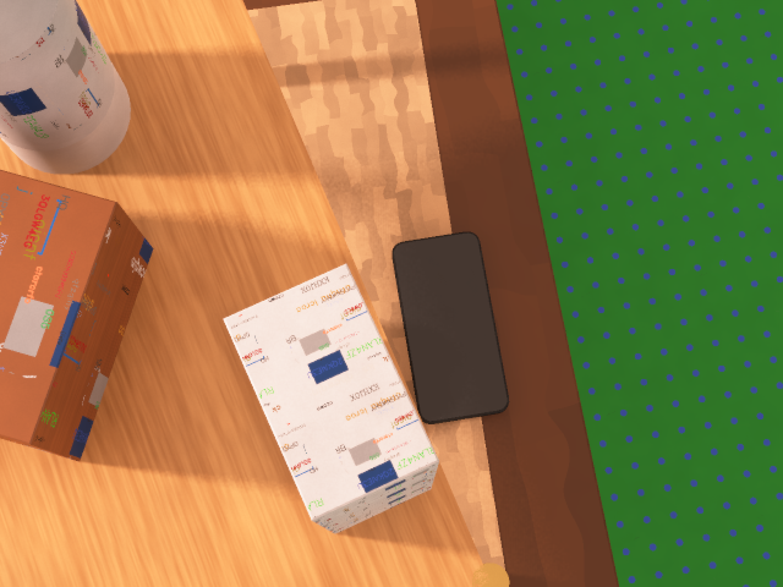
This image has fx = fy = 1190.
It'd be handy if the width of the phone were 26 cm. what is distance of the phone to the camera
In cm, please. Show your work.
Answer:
True span ~ 7.6 cm
Edges: (404, 335), (494, 320)
Span in the image = sqrt((494 - 404)**2 + (335 - 320)**2) = 91 px
Distance = focal length * true span / span in the image = 1190 * 7.6 / 91 = 99.4 cm
